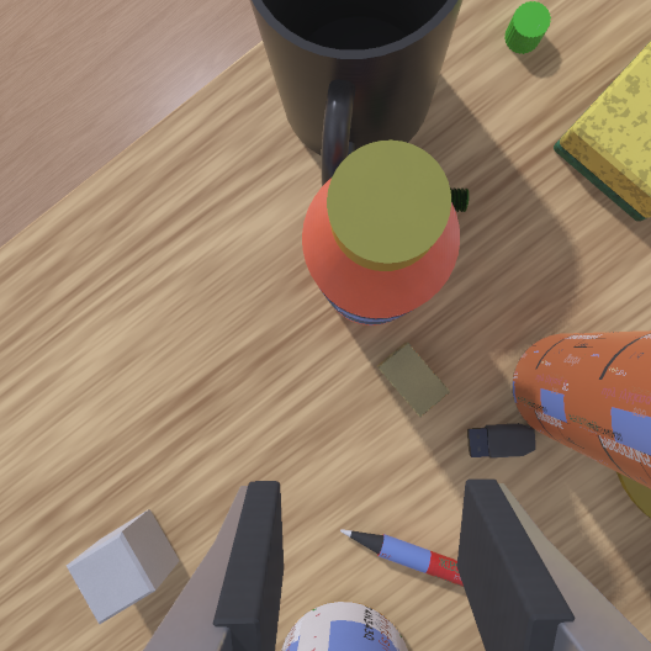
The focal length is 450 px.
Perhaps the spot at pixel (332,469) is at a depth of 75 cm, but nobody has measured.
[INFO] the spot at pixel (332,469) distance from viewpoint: 23.6 cm
